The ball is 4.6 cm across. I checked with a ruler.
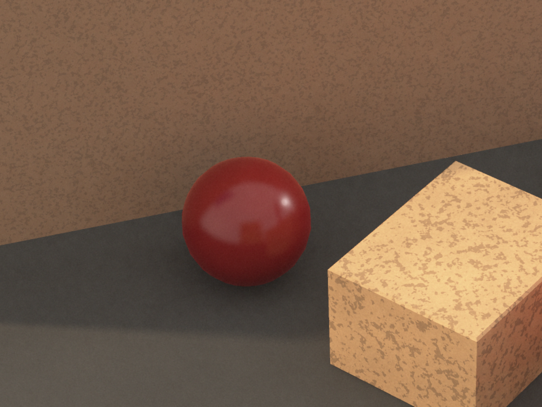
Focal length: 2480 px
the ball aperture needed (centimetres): 4.6
